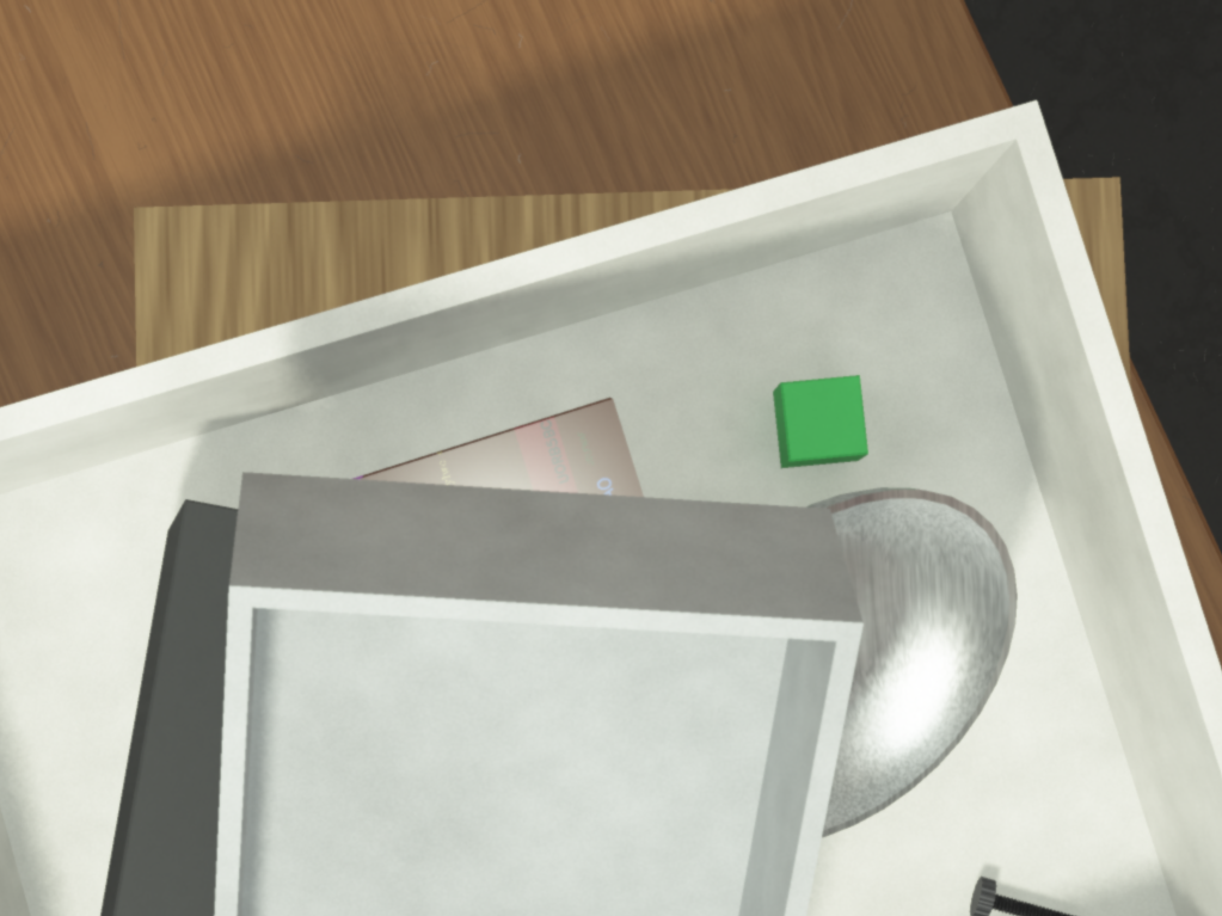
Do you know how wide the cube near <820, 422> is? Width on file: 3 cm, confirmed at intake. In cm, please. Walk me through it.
Physical size ≈ 3.0 cm (your figure)
No estimate is needed, so the answer is 3.0 cm.
